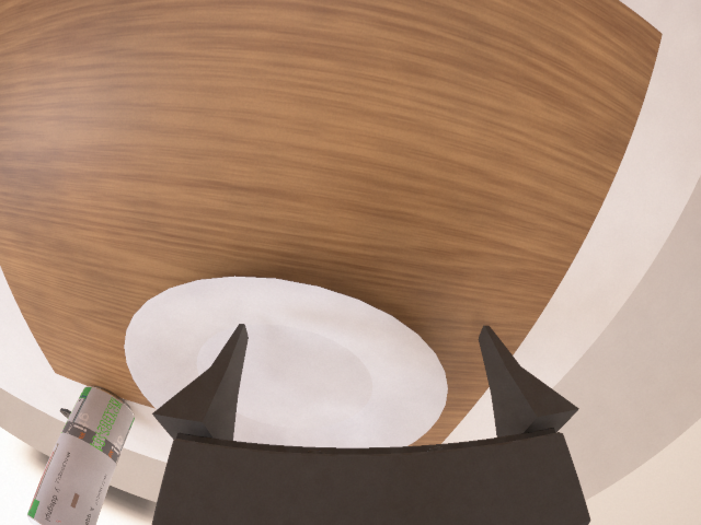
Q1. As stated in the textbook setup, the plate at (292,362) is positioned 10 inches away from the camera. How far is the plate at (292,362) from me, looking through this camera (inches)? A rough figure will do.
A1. The stated value is 10 inches.

